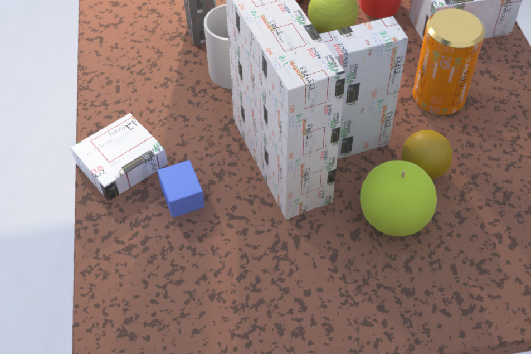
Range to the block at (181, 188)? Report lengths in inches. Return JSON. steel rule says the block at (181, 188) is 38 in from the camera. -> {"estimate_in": 38}
